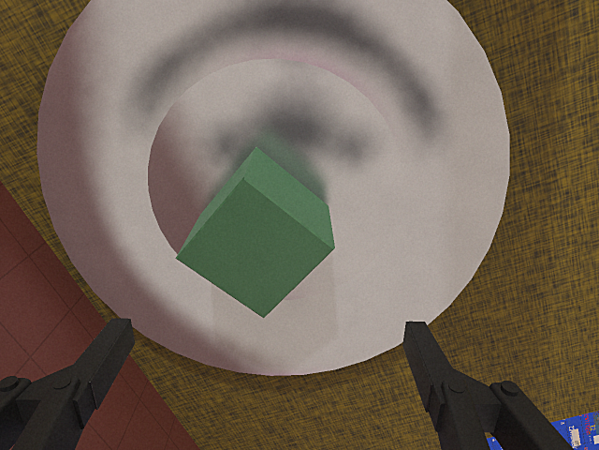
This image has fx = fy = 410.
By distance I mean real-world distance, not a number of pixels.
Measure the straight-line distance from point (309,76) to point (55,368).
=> 8.7 inches
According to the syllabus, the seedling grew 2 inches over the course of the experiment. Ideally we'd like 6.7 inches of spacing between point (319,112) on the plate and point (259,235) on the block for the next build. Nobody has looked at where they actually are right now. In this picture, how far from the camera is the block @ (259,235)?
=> 7.7 inches
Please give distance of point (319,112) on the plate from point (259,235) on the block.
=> 3.1 inches
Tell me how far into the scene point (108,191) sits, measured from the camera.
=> 9.4 inches
